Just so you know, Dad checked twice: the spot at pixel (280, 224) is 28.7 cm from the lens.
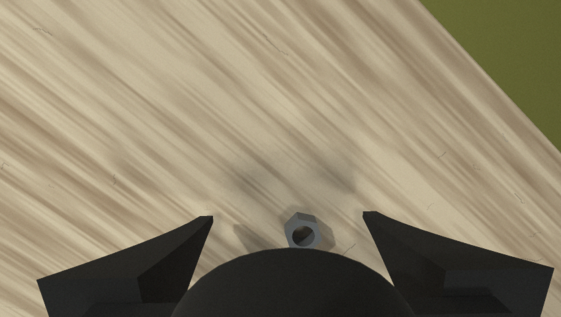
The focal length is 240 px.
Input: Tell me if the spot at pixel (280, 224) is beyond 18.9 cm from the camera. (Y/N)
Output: Y
